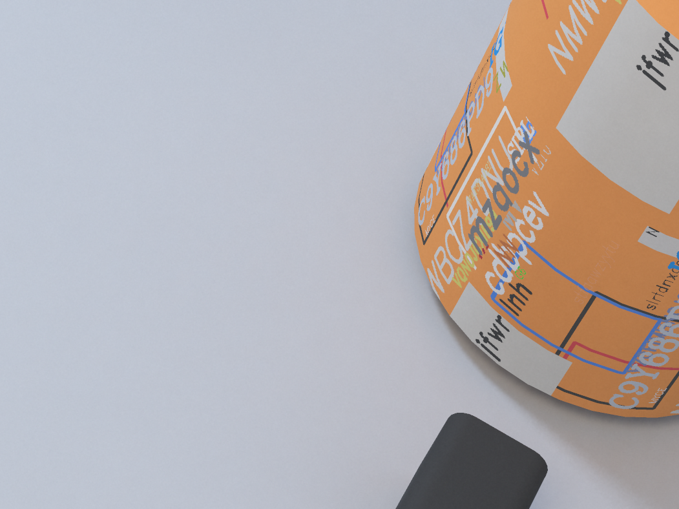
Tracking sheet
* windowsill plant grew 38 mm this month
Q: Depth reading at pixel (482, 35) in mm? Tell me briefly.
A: About 560 mm.
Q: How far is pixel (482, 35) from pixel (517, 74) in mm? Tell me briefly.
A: It's about 106 mm.
